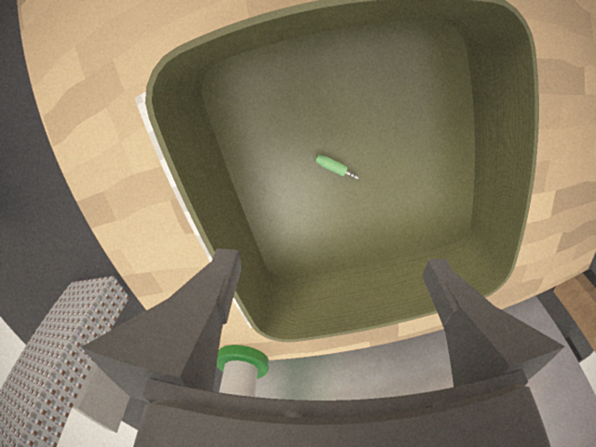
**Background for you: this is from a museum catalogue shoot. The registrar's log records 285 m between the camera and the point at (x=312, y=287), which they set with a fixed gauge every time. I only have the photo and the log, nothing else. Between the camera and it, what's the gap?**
It looks closer to 285 millimeters, so I'd double-check that 285 m.

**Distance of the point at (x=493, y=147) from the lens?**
185 millimeters

